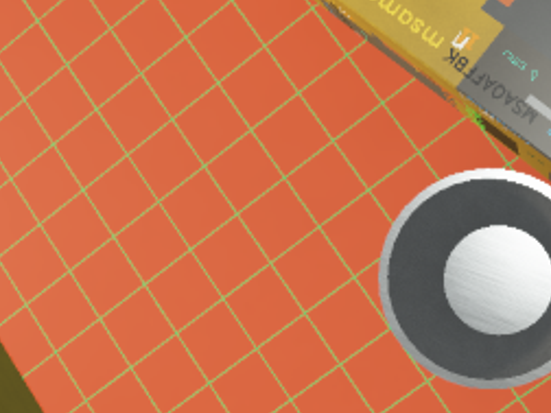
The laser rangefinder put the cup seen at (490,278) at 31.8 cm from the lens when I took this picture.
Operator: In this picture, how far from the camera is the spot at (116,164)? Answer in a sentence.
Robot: The spot at (116,164) sits 36.6 cm from the camera.
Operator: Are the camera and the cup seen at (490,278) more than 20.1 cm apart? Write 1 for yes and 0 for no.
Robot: 1
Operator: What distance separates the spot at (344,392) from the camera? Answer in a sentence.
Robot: The scene depth at the spot at (344,392) is 33.3 cm.
